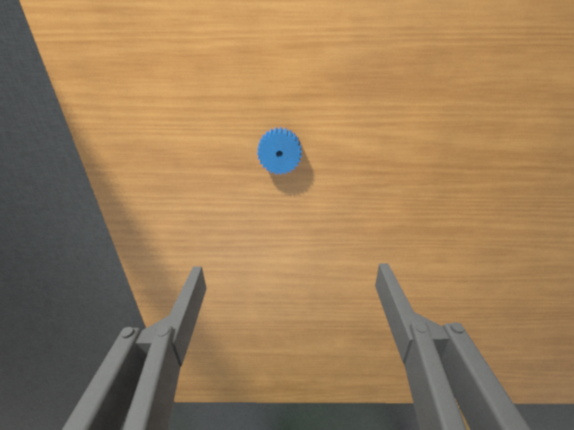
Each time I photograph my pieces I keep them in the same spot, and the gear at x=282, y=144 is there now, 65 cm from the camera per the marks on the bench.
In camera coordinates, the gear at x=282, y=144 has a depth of 65 cm.
